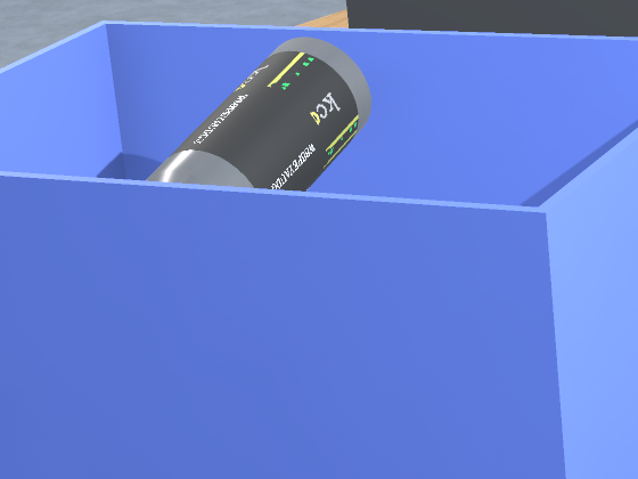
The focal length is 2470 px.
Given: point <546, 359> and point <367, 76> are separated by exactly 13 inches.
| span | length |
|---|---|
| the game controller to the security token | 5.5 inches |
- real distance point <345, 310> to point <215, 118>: 7.5 inches
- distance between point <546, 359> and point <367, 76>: 13 inches
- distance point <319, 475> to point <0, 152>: 12.1 inches
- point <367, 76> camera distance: 51 inches
